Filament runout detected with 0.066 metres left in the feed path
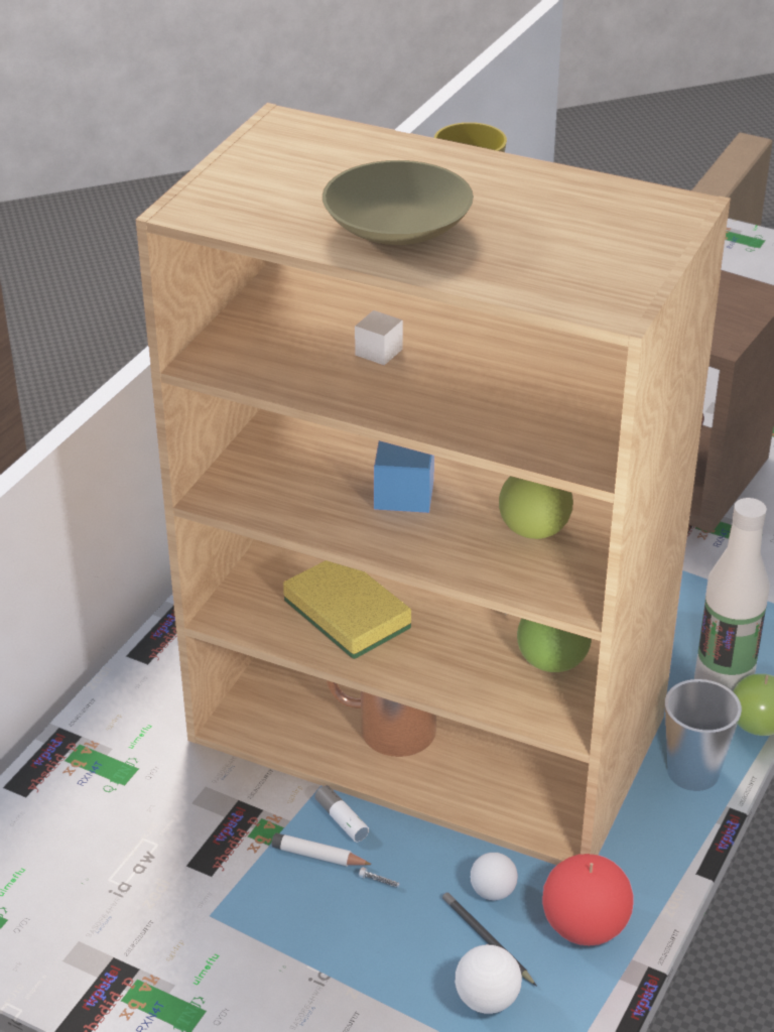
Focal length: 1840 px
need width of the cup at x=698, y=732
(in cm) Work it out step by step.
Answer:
Distance from the camera ~ 173.7 cm
Edges: (666, 735), (733, 735)
Span in the image = 733 - 666 = 67 px
Actual span = distance from the camera * span in the image / focal length = 173.7 * 67 / 1840 = 6.3 cm
